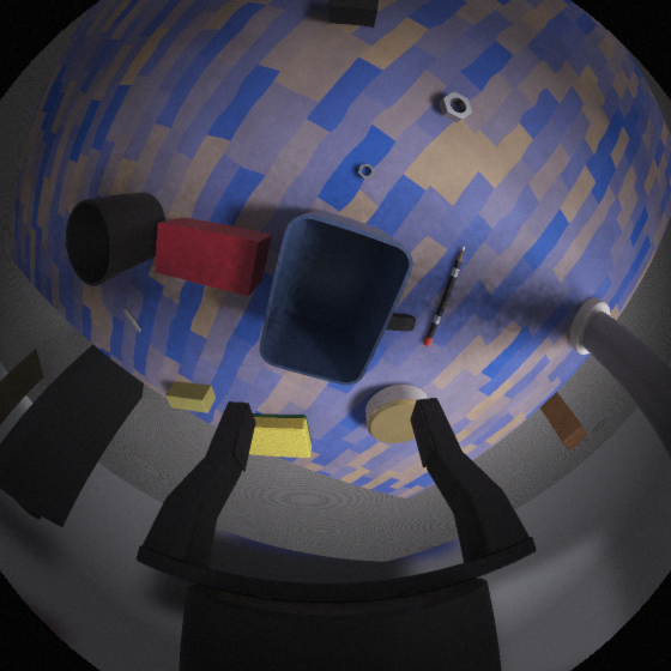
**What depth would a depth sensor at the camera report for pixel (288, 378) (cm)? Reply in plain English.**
30.7 centimeters, roughly.

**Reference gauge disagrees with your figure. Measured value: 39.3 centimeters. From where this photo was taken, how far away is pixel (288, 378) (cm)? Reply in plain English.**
Depth: 39.3 centimeters.

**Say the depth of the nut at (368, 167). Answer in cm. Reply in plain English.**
23.7 centimeters from the camera.

